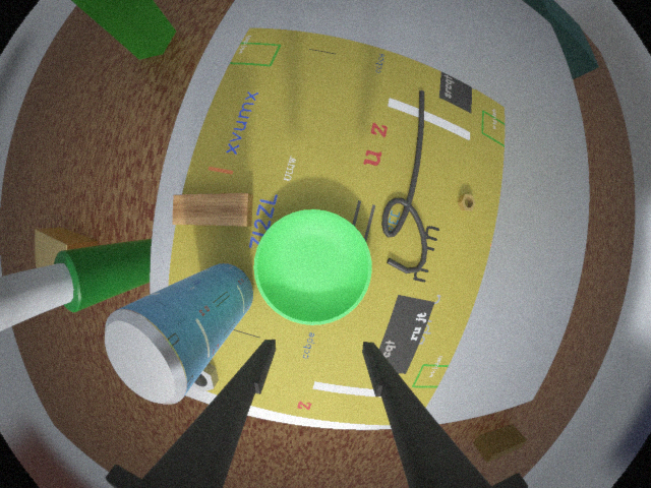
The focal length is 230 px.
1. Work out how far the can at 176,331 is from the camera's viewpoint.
The can at 176,331 is at a depth of 0.084 m.
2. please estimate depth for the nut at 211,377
In camera coordinates, the nut at 211,377 has a depth of 0.196 m.
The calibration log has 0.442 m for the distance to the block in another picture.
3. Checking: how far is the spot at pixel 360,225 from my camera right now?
The distance from the camera to the spot at pixel 360,225 is 0.205 m.
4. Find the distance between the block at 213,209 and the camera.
The depth of the block at 213,209 is 0.183 m.
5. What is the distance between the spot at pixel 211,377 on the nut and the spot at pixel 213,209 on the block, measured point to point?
Going straight from the spot at pixel 211,377 on the nut to the spot at pixel 213,209 on the block covers 0.171 m.
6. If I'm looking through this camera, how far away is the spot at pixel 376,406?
The spot at pixel 376,406 is at a depth of 0.224 m.
